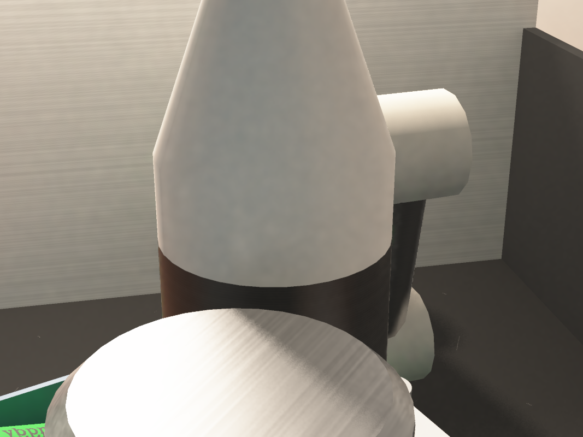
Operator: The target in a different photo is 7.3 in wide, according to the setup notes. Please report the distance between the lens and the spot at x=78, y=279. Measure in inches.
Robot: 57.6 in or so.
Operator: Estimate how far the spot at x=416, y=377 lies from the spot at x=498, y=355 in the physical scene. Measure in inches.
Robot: Just about 13.9 in.
